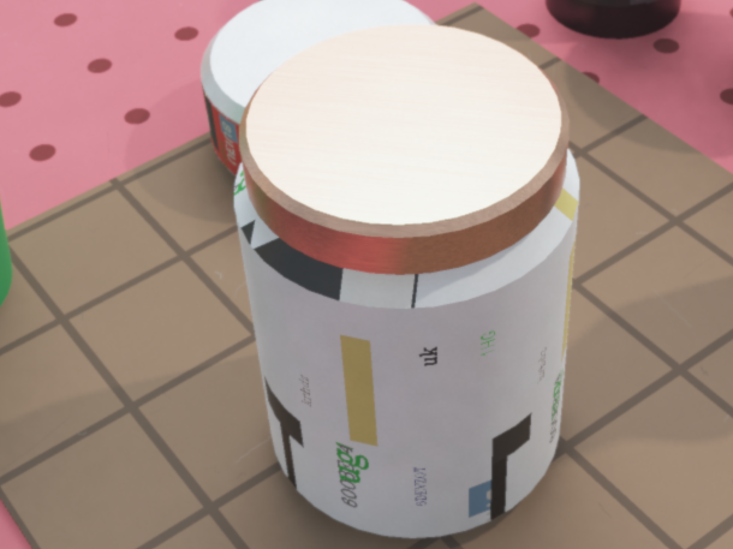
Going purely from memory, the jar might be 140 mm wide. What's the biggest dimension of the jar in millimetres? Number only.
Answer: 130
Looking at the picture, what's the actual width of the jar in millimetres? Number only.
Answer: 76
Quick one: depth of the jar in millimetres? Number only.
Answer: 280
